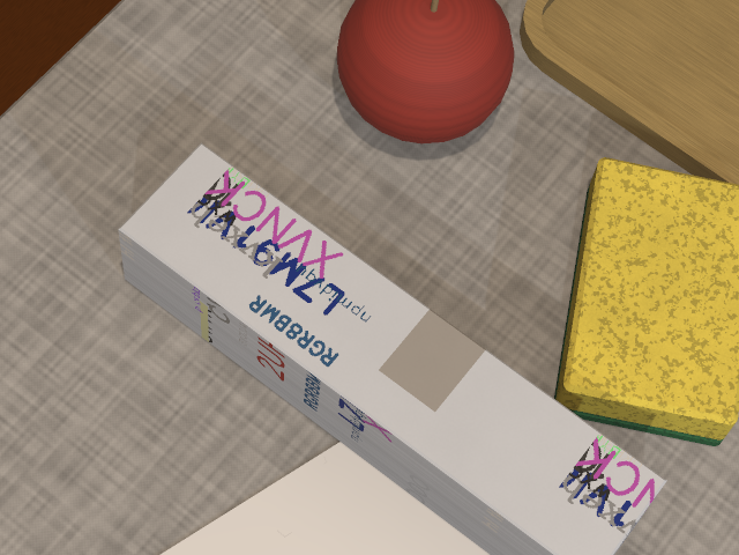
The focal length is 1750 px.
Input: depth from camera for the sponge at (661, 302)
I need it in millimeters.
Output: 641 mm
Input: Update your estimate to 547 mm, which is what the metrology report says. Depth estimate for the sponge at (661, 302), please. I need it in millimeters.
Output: 547 mm
